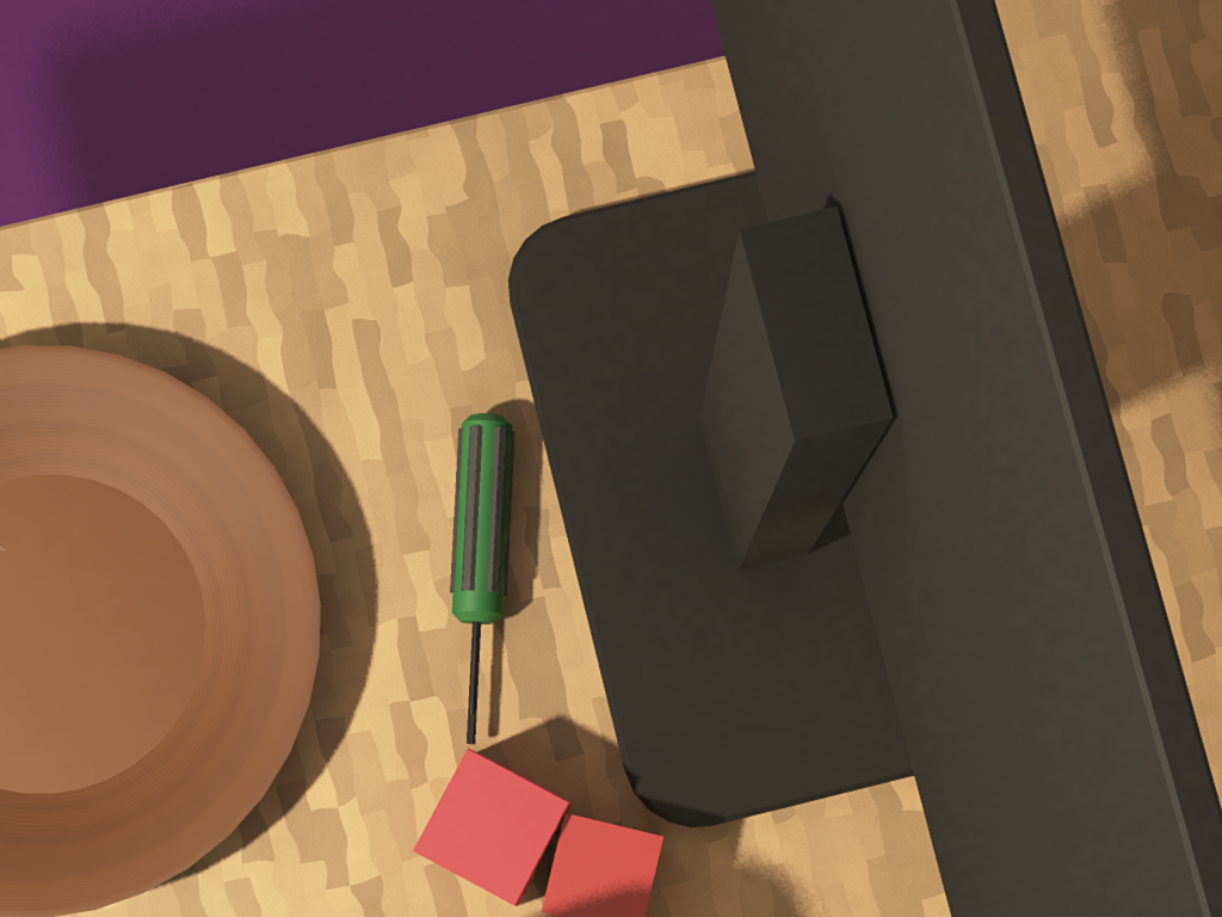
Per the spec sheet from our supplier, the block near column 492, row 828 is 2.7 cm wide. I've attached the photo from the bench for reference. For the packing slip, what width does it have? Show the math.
True span ≈ 2.7 cm (as stated)
Answer: 2.7 cm
